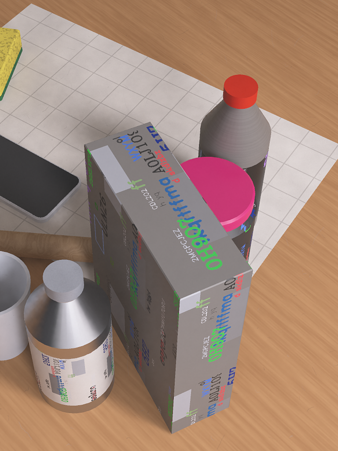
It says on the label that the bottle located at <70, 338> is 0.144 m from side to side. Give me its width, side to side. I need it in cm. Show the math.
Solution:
Physical span ≈ 14.4 cm (given)
No estimate is needed, so the answer is 14.4 cm.
